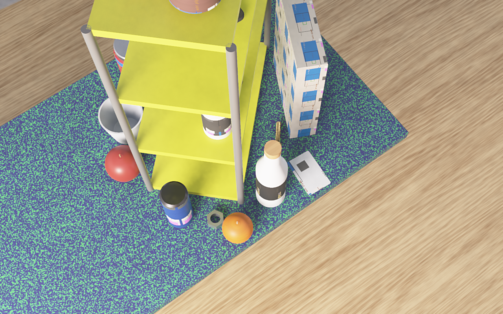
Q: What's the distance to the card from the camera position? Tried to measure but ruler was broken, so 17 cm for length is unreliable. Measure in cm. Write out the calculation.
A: Real size ≈ 8.5 cm
Endpoints: (297, 156), (320, 189)
Size in the image = √((320 - 297)² + (189 - 156)²) = 40 px
Focal length ≈ 690 px
Depth = focal length × real size / size in the image = 690 × 8.5 / 40 = 146.6 cm
